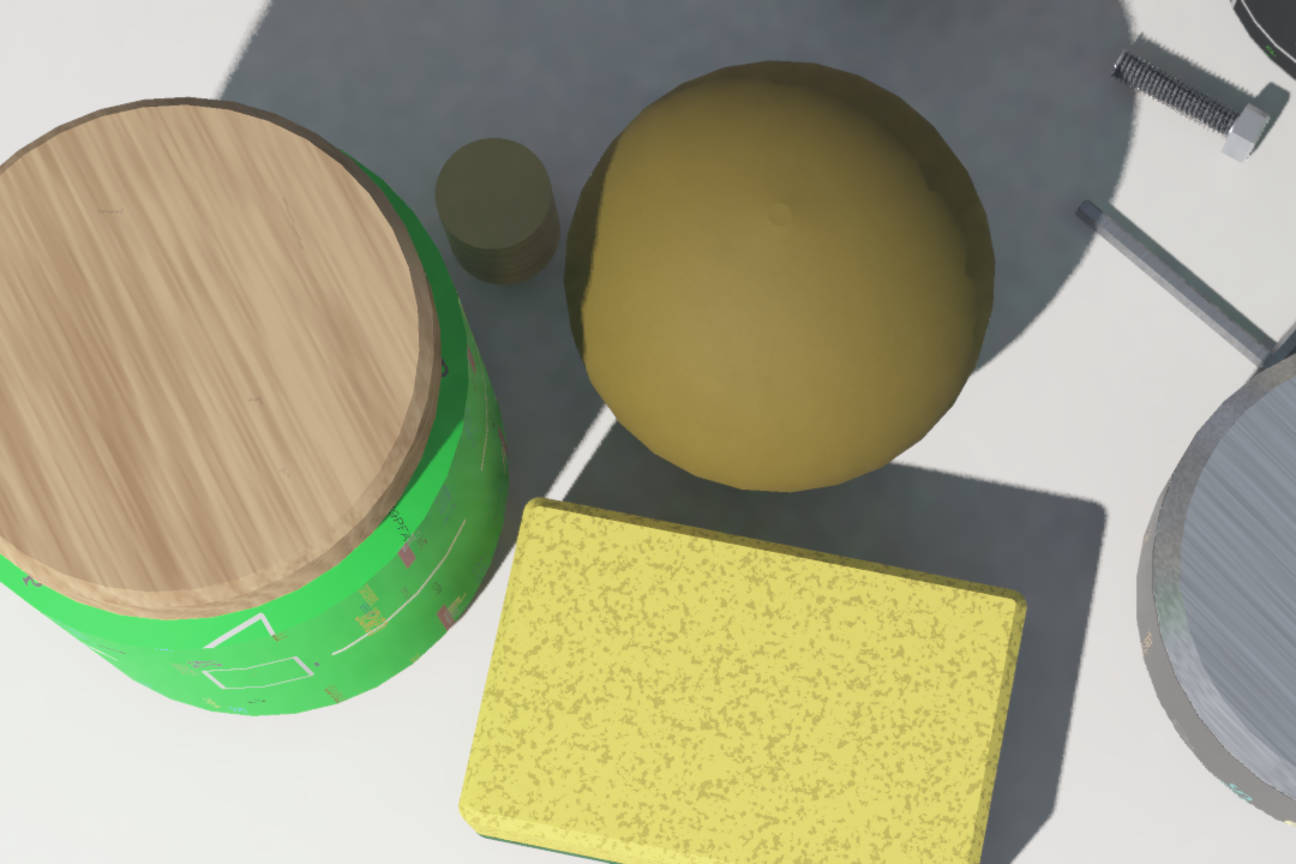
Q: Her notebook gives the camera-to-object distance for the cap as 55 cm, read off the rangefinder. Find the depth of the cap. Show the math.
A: Distance from the camera ≈ 55.0 cm (your figure)
There's nothing to calculate: the depth is 55.0 cm.
